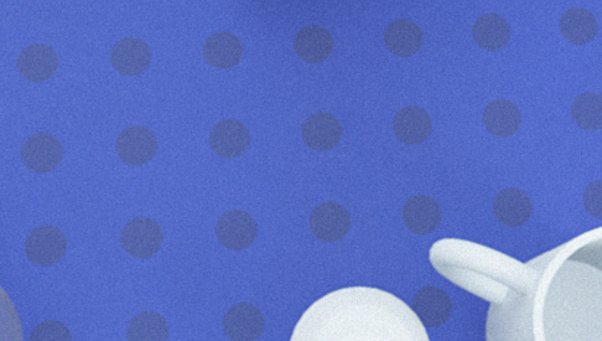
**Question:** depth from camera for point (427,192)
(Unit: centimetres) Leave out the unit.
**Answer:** 43.3

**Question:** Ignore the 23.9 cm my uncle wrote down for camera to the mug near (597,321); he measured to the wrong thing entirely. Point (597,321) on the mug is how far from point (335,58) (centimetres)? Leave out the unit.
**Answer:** 16.3

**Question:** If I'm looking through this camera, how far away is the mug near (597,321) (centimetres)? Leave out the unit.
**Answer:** 41.7

